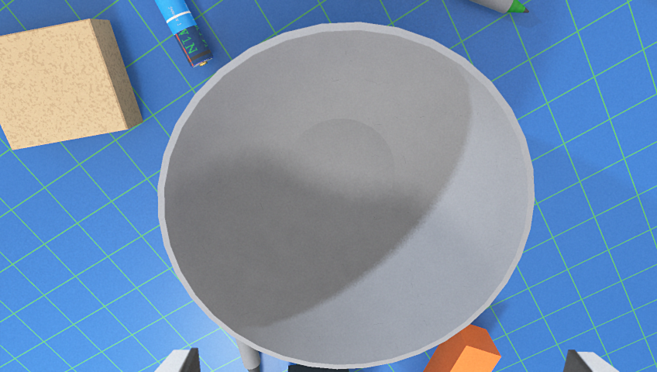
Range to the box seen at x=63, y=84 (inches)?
8.8 inches
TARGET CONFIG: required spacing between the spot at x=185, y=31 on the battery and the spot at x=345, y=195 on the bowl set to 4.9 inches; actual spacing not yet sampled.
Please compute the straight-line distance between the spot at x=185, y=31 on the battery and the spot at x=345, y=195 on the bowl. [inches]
5.4 inches
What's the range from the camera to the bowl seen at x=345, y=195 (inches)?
10.6 inches
